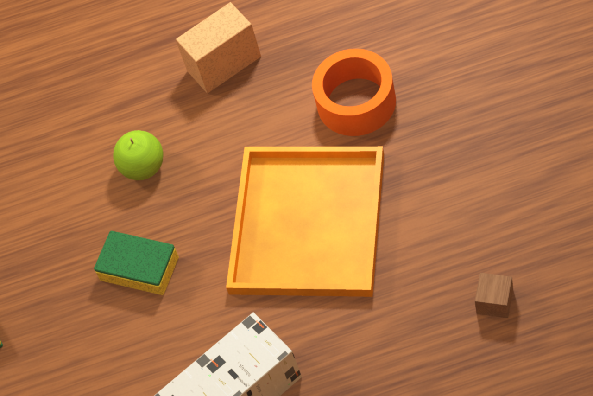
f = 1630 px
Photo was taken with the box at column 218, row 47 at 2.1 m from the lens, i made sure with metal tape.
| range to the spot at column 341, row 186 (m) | 2.04 |
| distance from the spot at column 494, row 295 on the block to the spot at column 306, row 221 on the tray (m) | 0.26 |
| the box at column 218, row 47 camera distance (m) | 2.1 |
